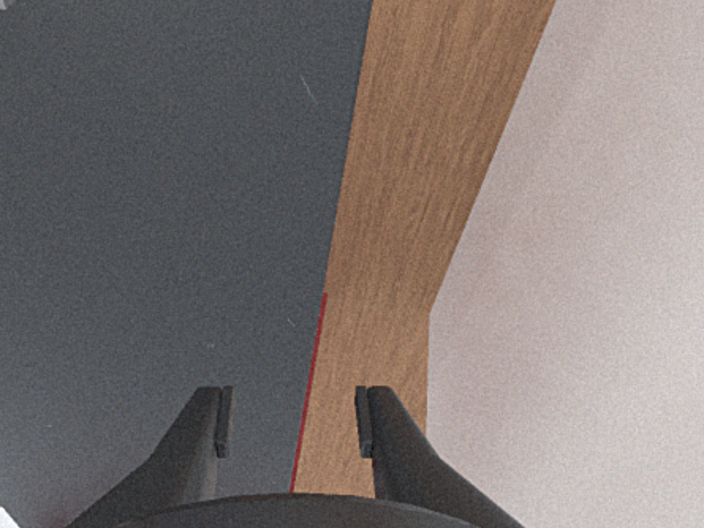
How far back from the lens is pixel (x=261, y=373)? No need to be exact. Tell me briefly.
The camera is separated from pixel (x=261, y=373) by 63 centimetres.
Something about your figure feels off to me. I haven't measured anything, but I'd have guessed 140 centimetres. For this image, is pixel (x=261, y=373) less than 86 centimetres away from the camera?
yes
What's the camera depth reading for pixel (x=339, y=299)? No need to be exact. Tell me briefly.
Measured from the camera, pixel (x=339, y=299) is 193 centimetres away.
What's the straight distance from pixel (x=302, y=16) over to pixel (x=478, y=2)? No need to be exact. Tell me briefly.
As the crow flies, pixel (x=302, y=16) to pixel (x=478, y=2) is 99 centimetres.
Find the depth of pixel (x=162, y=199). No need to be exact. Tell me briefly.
Measured from the camera, pixel (x=162, y=199) is 46 centimetres away.
